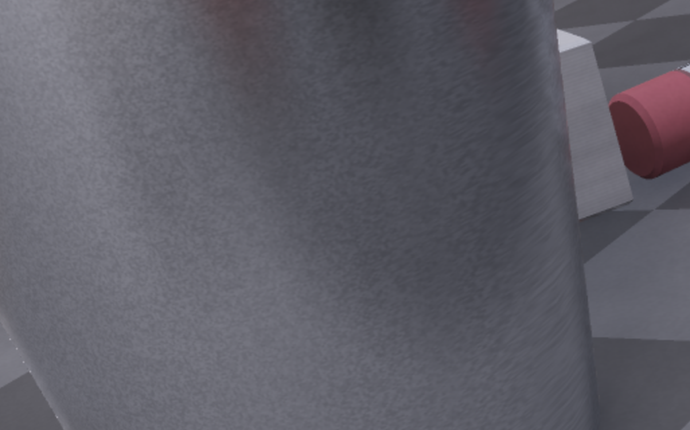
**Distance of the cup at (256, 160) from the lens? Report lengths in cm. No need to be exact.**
Looks like 13 cm.

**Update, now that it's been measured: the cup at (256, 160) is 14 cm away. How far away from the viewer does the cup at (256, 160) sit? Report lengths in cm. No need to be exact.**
No need to estimate: it's 14 cm.

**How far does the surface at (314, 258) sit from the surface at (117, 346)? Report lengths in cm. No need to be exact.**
I get 2 cm.

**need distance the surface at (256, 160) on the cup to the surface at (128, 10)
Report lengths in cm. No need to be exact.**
I get 2 cm.

